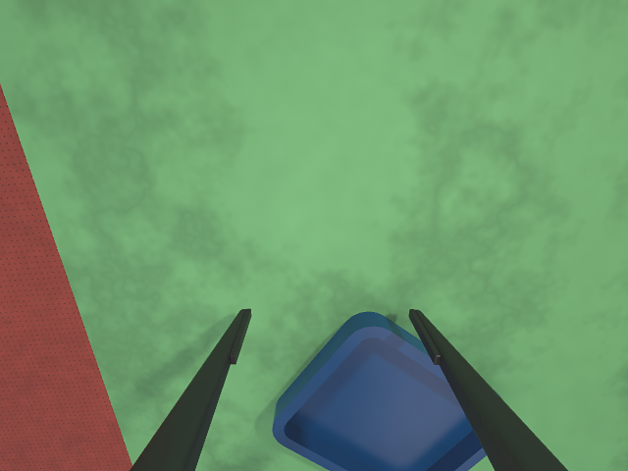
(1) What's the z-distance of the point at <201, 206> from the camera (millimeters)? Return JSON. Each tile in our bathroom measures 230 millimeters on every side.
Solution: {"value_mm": 134}
